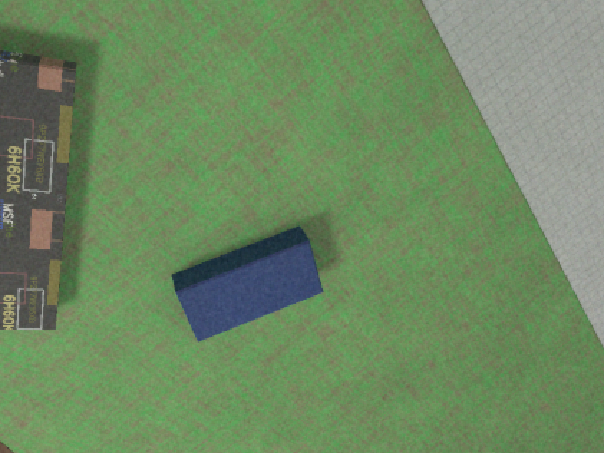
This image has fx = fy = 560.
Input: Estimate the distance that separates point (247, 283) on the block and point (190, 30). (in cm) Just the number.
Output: 15
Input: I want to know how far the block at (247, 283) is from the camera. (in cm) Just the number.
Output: 35
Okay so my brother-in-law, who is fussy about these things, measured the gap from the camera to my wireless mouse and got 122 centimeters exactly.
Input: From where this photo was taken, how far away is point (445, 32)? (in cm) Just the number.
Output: 124
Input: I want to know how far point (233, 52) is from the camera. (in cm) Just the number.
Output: 30
